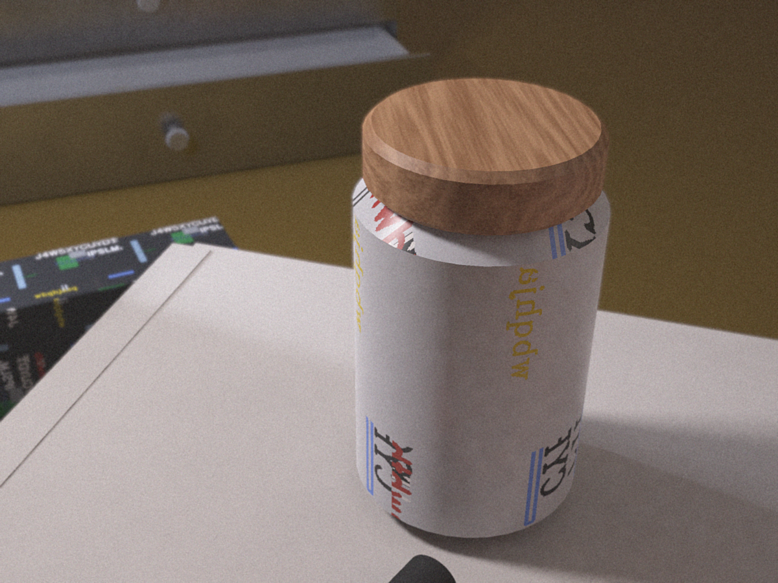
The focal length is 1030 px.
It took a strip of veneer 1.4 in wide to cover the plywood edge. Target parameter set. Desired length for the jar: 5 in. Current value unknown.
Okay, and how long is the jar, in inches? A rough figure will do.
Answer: Approx. 4 in
